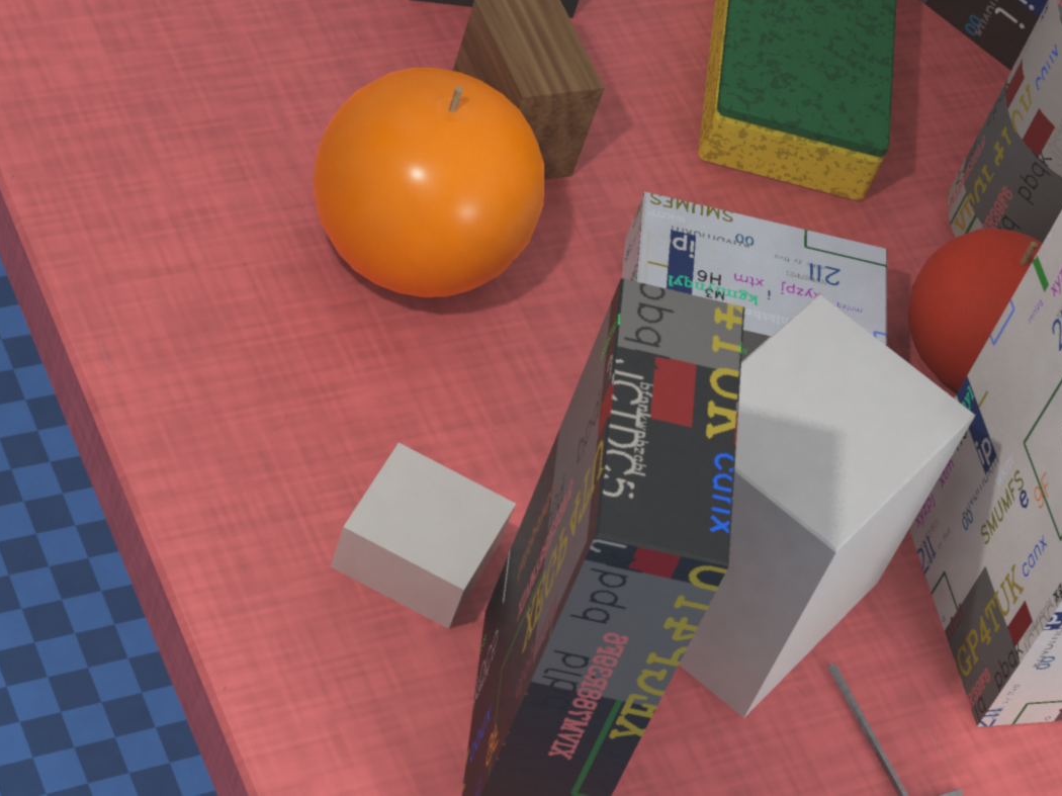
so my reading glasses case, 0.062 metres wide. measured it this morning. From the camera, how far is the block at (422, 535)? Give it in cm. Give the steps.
Physical size ≈ 4.5 cm
Edges: (359, 501), (485, 567)
Size in pixels = √((485 - 359)² + (567 - 501)²) = 142 px
Focal length ≈ 2890 px
Distance from the camera = focal length × physical size / size in pixels = 2890 × 4.5 / 142 = 91.6 cm
